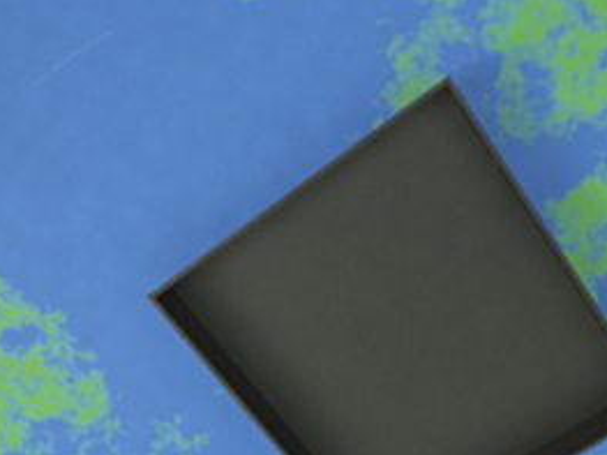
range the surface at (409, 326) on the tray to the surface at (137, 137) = 161 millimeters
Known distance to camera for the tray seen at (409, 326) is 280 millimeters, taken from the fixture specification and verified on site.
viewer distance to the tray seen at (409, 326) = 280 millimeters
